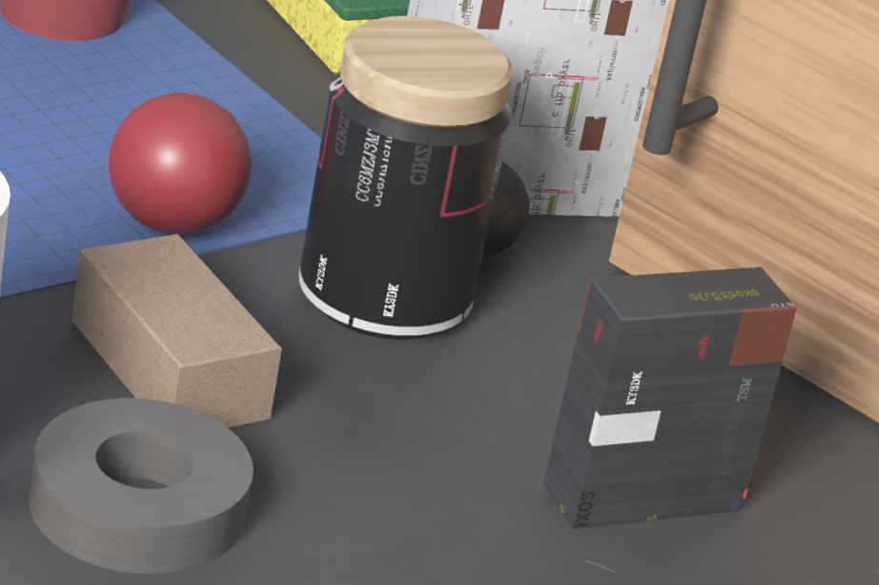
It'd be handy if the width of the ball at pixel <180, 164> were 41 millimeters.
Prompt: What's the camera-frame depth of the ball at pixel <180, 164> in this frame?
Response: 1021 millimeters

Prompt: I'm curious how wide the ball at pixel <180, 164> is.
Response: 53 millimeters

